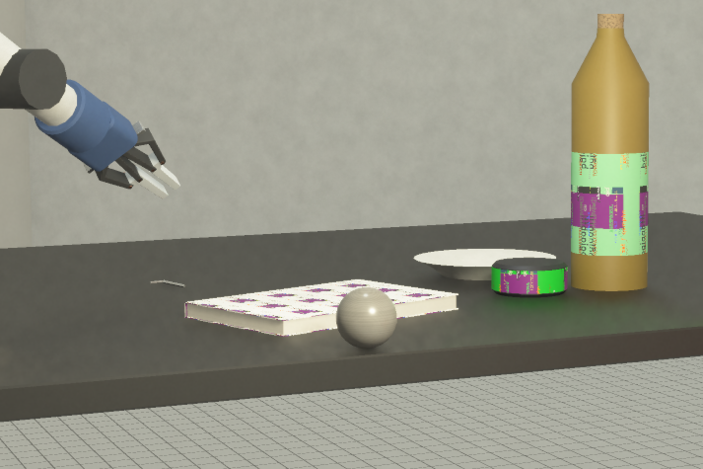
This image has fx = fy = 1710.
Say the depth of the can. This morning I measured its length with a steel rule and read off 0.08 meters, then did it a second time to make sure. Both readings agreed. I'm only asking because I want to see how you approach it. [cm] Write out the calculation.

Actual size: about 8.0 cm, as given
Endpoints: (492, 277), (567, 277)
Size in pixels = 567 - 492 = 75 px
Depth = focal length * actual size / size in pixels = 1710 * 8.0 / 75 = 182.4 cm
